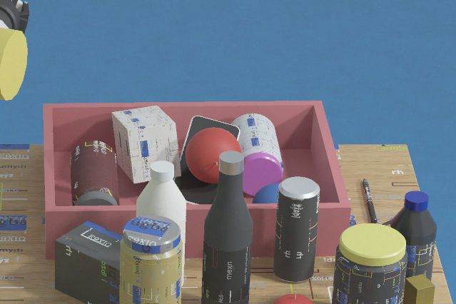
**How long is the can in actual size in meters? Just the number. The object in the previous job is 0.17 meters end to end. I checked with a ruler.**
0.14

